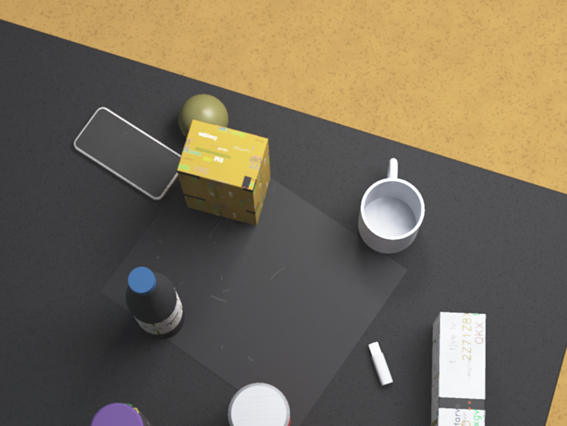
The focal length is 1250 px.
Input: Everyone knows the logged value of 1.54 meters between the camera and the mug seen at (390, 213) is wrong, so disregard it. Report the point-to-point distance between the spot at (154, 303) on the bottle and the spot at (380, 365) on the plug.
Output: The distance is about 0.32 meters.
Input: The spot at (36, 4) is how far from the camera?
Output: I'd estimate 2.78 meters.
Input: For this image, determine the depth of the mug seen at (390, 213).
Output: Estimated at 1.66 meters.
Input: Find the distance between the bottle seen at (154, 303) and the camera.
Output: 1.47 meters, roughly.
